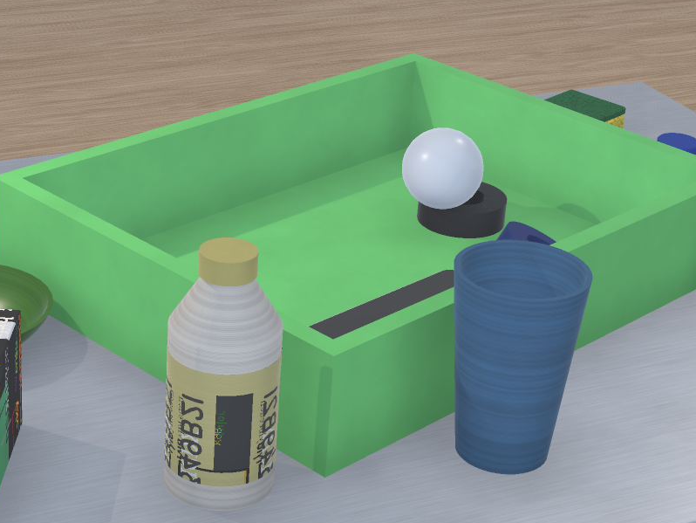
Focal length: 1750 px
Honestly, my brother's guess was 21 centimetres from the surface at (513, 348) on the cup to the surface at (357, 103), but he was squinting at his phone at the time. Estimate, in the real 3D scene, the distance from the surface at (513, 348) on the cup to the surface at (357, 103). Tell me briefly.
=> Around 43 centimetres.
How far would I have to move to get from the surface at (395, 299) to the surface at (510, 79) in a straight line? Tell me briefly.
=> About 253 centimetres apart.
